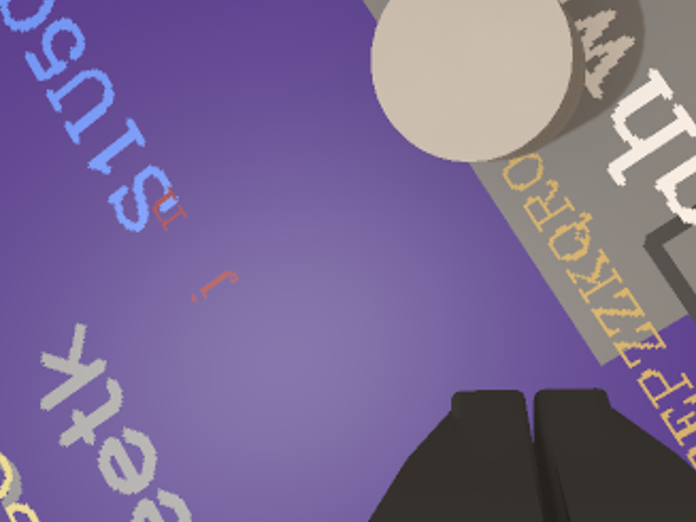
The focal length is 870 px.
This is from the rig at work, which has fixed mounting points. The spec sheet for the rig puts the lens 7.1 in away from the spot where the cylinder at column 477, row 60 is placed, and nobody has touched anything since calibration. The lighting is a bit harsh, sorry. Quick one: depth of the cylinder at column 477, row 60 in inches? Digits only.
7.1
